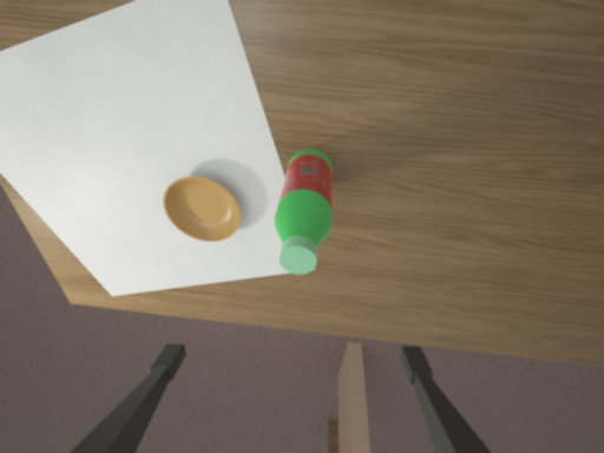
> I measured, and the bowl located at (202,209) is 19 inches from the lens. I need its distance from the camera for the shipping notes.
The stated value is 19 inches.
